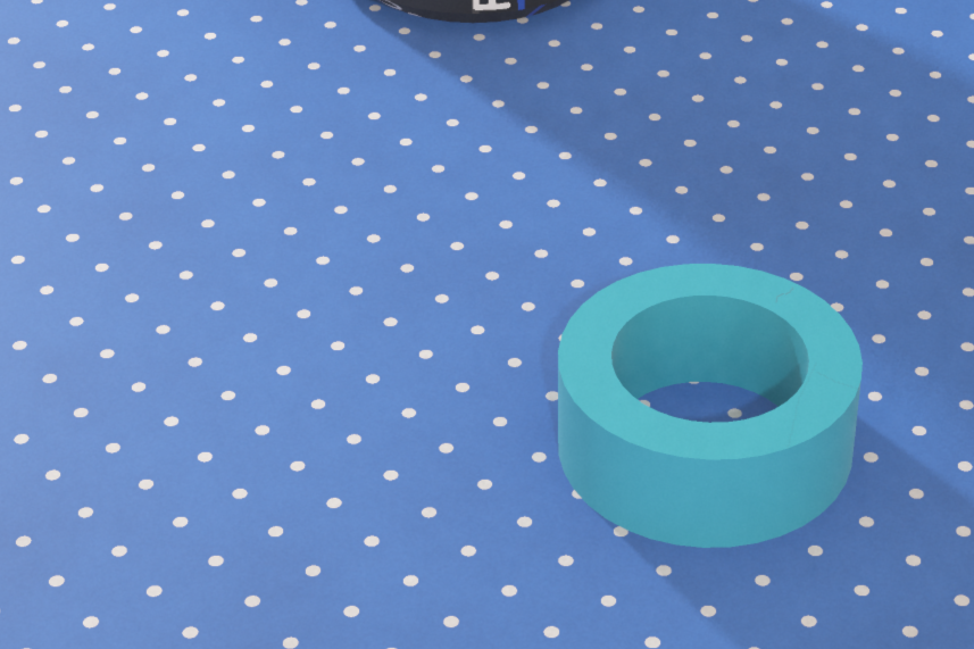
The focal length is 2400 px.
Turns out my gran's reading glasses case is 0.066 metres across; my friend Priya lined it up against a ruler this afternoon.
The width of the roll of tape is 0.048 metres.
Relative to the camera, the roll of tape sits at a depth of 0.37 metres.
